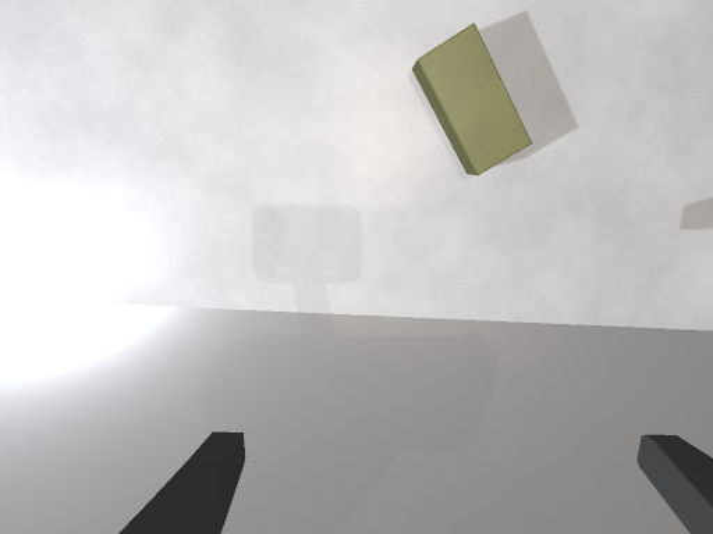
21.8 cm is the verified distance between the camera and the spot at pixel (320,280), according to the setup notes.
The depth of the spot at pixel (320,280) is 21.8 cm.
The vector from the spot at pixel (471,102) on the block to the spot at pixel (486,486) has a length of 21.8 cm.
